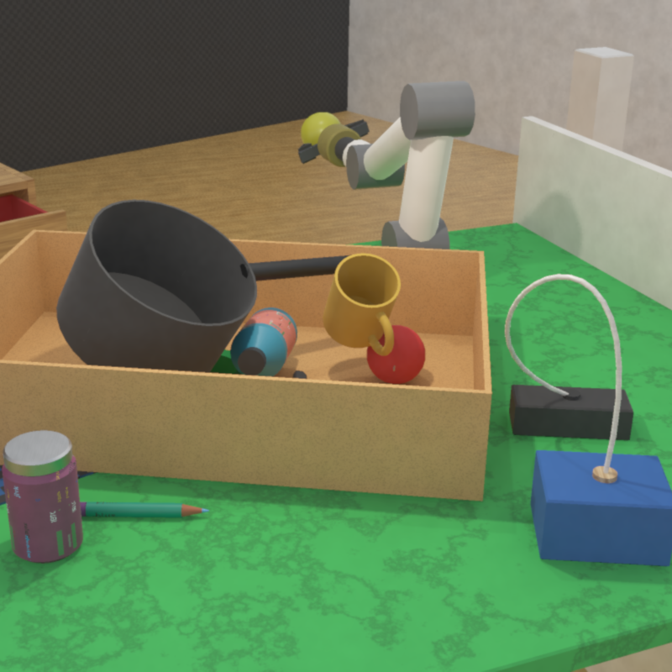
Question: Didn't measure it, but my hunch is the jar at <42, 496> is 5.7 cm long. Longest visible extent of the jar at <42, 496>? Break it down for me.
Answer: Distance from the camera ≈ 98.3 cm
Endpoints: (34, 431), (51, 562)
Span in the image = √((51 - 34)² + (562 - 431)²) = 132 px
Focal length ≈ 1090 px
True span = distance from the camera × span in the image / focal length = 98.3 × 132 / 1090 = 11.9 cm
